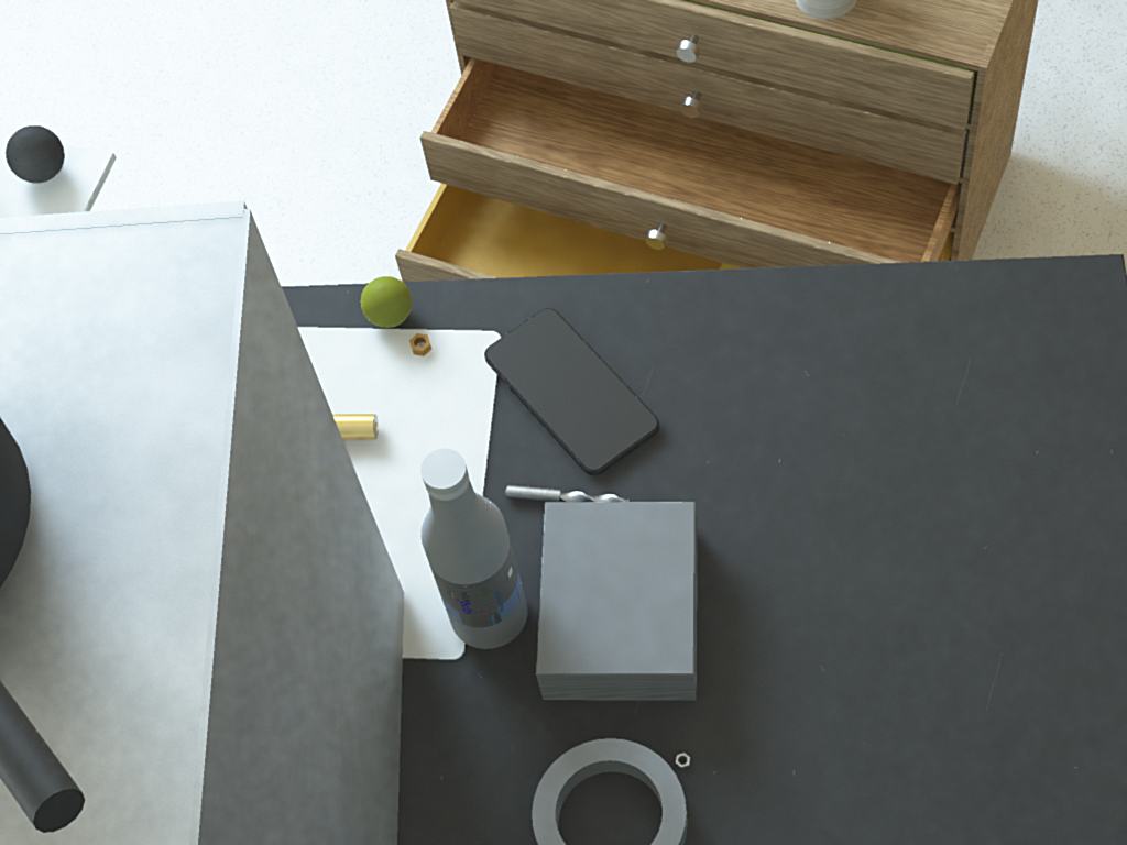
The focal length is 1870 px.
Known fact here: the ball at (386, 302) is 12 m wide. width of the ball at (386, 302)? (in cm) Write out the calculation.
12 m can't be right, so I'll go by the picture.
Depth: about 154.1 cm
Edge pixels: (361, 302), (412, 302)
Apparent size = 412 - 361 = 51 px
Real size = depth * apparent size / focal length = 154.1 * 51 / 1870 = 4.2 cm
